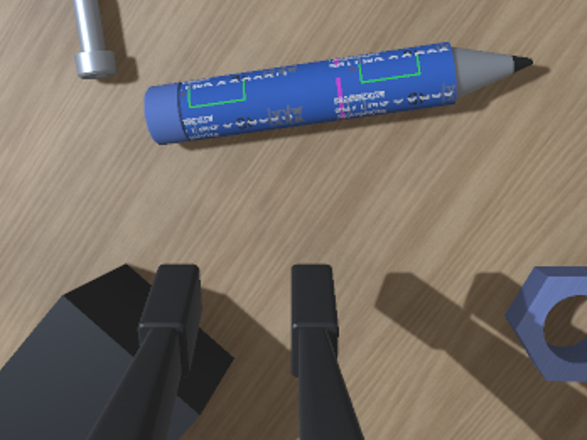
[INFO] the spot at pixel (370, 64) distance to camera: 19.7cm.
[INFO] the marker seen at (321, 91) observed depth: 19.8cm.
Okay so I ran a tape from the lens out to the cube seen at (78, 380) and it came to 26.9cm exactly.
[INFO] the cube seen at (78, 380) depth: 26.9cm.
